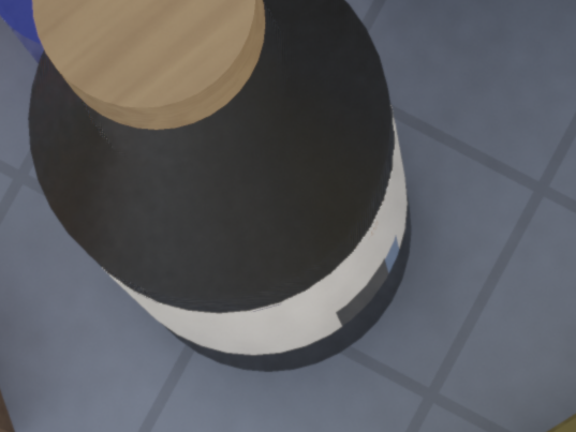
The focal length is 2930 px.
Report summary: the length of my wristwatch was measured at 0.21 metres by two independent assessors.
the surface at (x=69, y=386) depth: 0.618 metres
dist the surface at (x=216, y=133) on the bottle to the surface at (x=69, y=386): 0.207 metres
